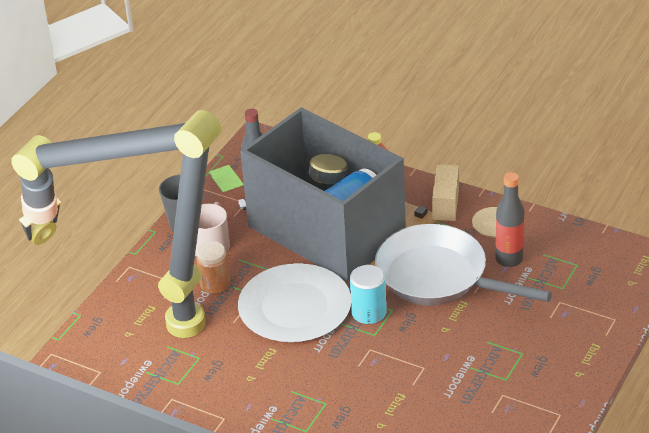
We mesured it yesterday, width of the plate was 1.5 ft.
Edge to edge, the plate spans 1.5 ft.
